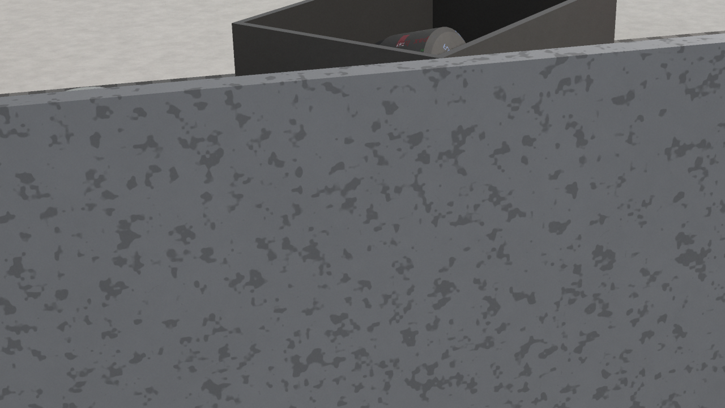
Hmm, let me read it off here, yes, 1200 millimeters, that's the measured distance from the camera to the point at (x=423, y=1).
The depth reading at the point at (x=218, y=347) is 594 millimeters.
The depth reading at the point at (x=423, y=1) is 1200 millimeters.
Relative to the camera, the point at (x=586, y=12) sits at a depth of 1048 millimeters.
